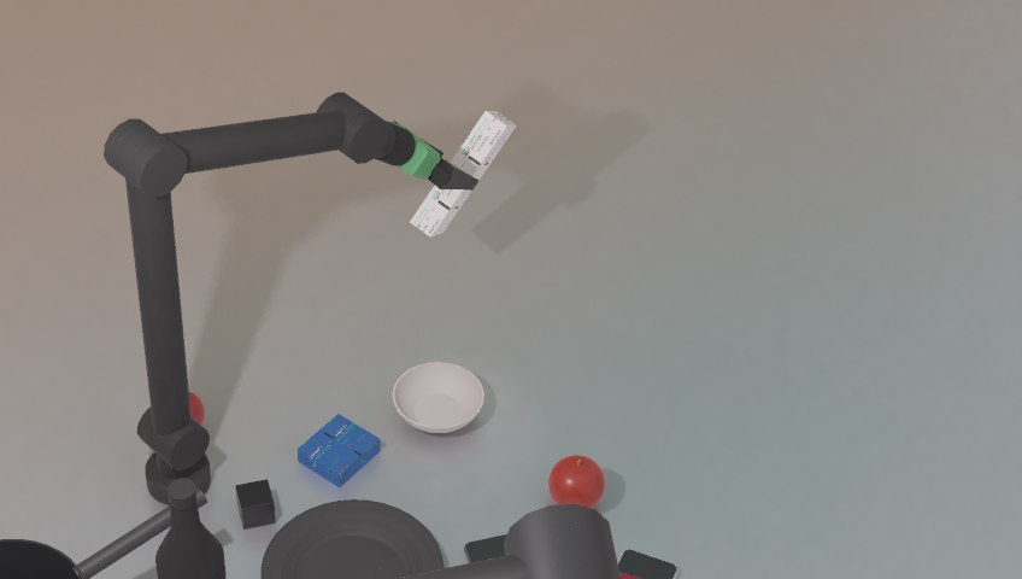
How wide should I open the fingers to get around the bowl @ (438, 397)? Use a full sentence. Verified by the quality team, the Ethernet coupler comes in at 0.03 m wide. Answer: For the bowl @ (438, 397), the width is 0.12 m.
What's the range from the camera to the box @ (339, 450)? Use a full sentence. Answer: The distance from the camera to the box @ (339, 450) is 2.39 m.
